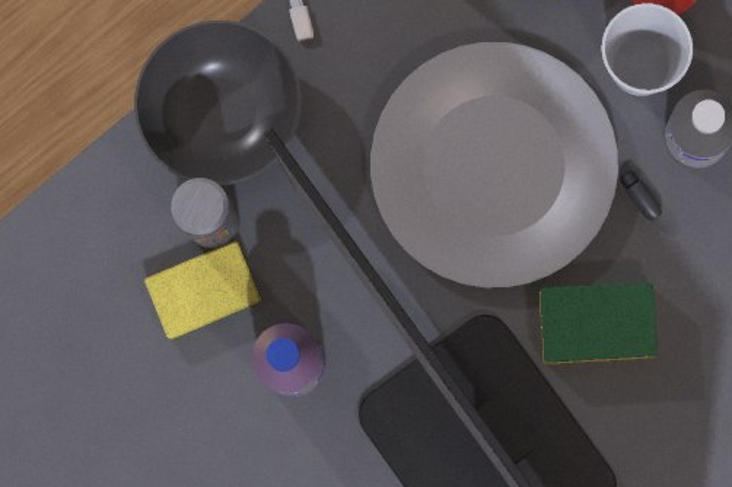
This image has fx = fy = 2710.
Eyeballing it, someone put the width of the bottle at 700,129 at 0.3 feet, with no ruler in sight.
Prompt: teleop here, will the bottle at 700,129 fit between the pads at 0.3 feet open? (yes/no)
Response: yes

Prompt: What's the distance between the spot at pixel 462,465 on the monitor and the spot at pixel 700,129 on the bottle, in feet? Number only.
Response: 1.3

